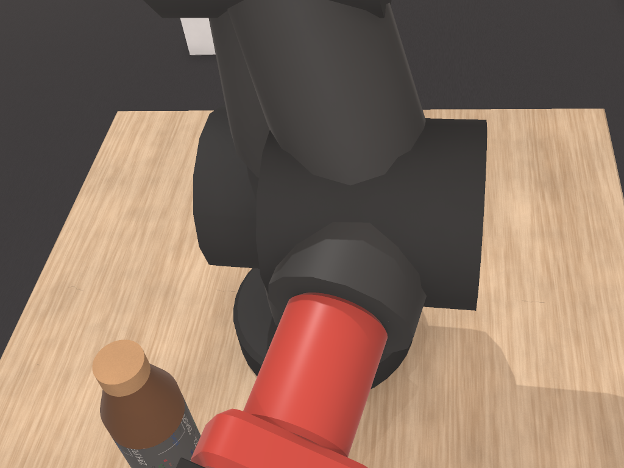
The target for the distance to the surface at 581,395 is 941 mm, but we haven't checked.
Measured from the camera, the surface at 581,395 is 537 mm away.
